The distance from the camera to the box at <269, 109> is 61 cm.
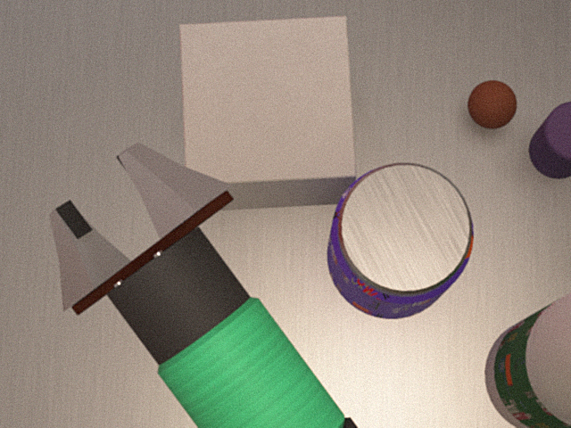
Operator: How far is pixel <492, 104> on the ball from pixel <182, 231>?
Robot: 22.6 cm
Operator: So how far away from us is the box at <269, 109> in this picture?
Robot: 61 cm
